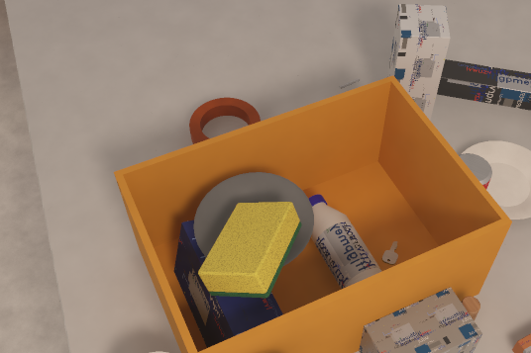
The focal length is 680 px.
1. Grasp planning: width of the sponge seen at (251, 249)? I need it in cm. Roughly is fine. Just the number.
8
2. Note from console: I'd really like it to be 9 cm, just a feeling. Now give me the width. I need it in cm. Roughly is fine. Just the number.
8
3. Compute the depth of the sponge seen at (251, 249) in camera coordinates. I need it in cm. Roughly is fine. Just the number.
72
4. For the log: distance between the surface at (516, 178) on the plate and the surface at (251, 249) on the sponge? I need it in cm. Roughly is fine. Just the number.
48
